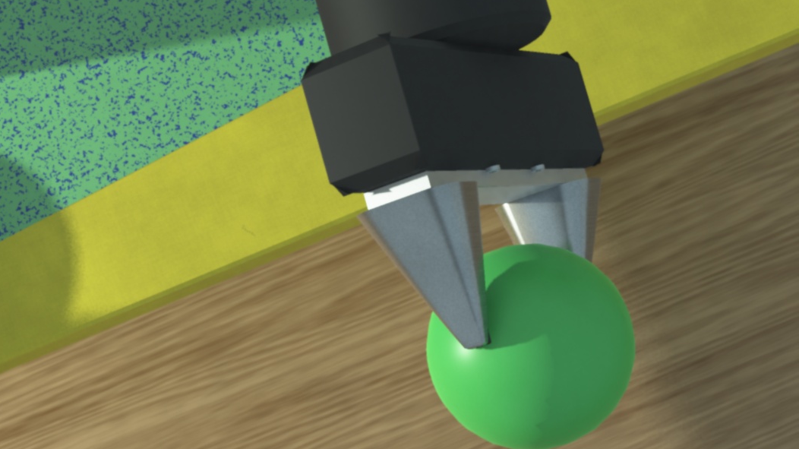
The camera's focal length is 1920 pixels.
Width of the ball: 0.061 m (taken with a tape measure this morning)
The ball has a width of 0.061 m.
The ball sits 0.552 m from the camera.
